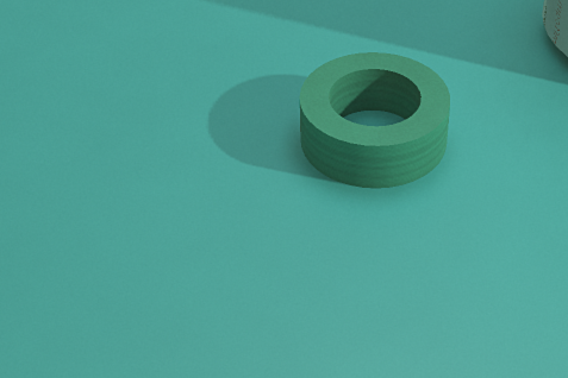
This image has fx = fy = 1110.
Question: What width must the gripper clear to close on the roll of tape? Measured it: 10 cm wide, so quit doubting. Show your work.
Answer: True size: about 10.0 cm (given)
Answer: 10.0 cm
